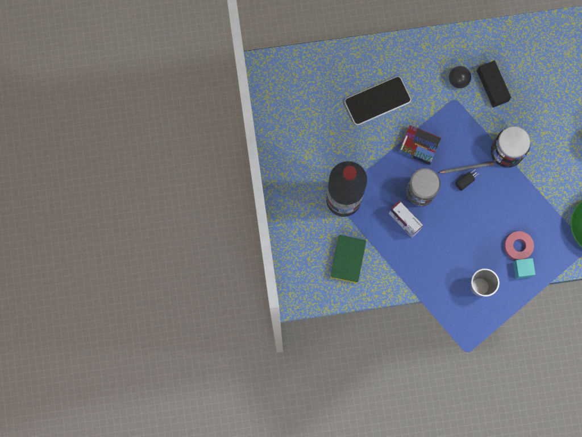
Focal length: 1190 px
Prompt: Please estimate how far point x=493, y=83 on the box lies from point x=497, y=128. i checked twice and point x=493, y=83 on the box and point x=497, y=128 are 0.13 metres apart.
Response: 0.13 metres.

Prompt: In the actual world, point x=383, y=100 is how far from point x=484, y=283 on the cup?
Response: 0.61 metres.

